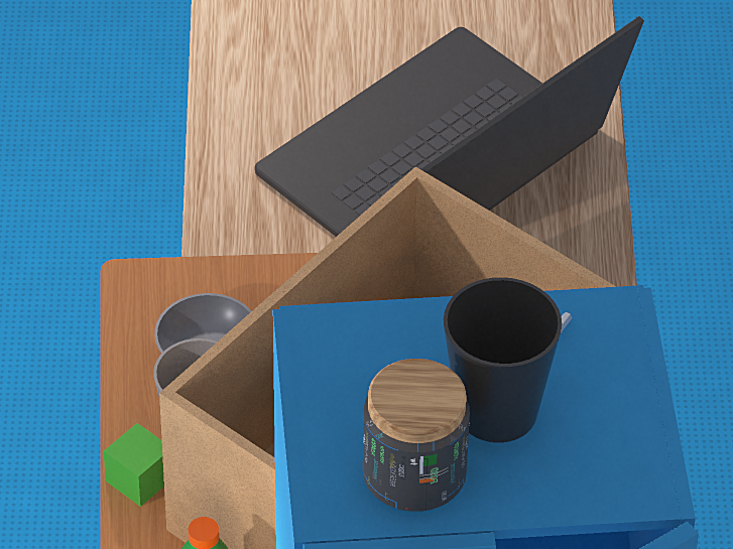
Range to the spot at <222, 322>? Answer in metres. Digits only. 3.65
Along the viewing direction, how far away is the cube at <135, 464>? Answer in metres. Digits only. 3.46
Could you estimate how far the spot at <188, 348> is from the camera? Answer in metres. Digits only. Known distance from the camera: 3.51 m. 3.51
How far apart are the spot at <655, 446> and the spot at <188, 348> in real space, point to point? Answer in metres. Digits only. 0.98
